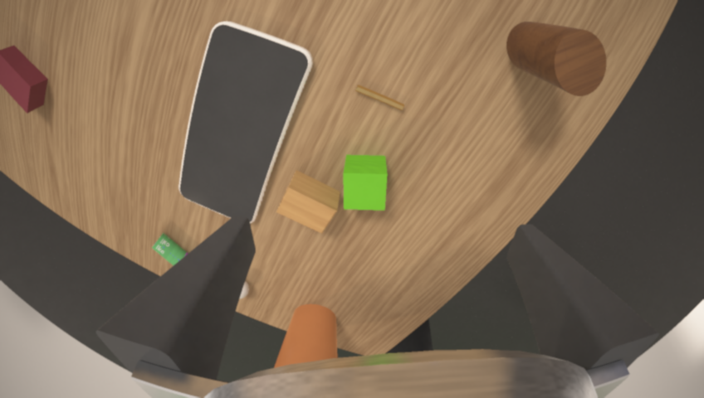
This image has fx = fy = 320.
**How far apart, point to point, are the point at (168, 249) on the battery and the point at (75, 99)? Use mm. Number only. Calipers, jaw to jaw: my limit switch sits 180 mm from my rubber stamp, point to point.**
181

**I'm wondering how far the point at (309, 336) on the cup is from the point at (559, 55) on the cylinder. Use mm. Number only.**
307

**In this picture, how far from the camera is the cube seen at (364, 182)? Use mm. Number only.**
213

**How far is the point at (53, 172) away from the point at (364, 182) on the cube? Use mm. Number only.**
371

